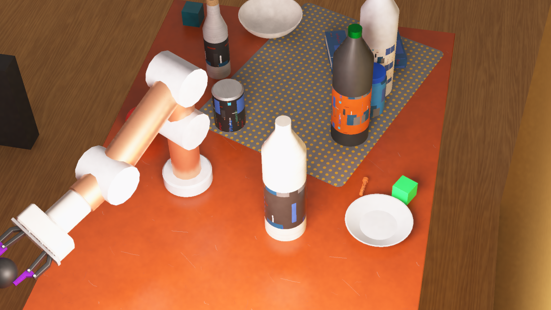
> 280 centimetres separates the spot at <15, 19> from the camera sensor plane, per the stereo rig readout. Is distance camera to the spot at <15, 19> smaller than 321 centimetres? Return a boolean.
True
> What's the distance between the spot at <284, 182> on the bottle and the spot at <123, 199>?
~25 centimetres.
